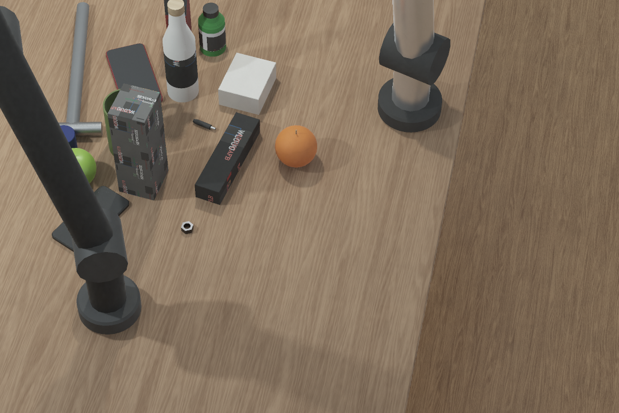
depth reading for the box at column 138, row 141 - 8 feet
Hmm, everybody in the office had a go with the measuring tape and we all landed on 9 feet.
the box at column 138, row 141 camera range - 9 feet
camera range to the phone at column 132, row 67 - 10 feet
